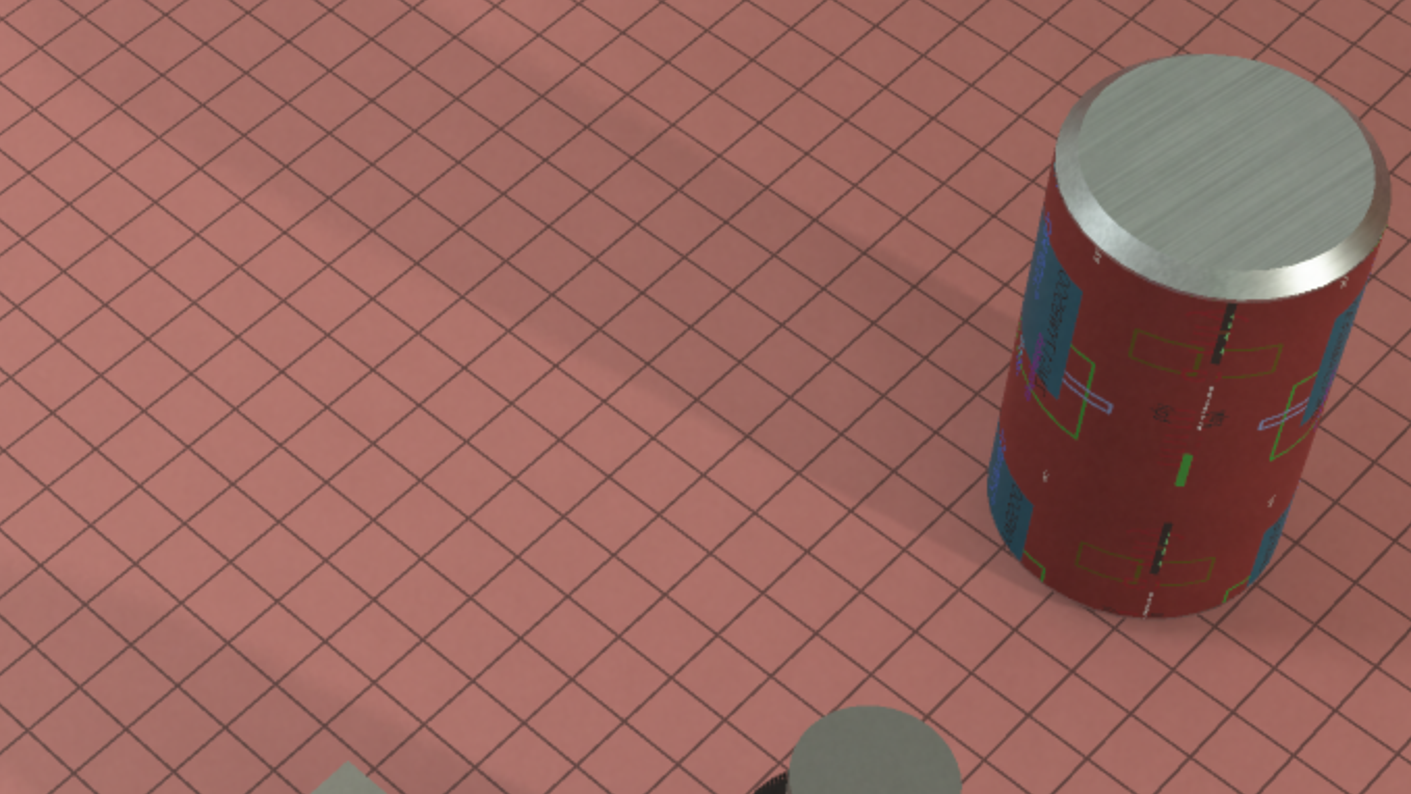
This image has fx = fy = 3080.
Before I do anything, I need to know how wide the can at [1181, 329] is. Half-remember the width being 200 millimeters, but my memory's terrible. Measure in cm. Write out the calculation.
Depth ≈ 63.7 cm
Edge pixels: (1028, 286), (1332, 387)
Apparent size = √((1332 - 1028)² + (387 - 286)²) = 320 px
True size = depth · apparent size / focal length = 63.7 · 320 / 3080 = 6.6 cm
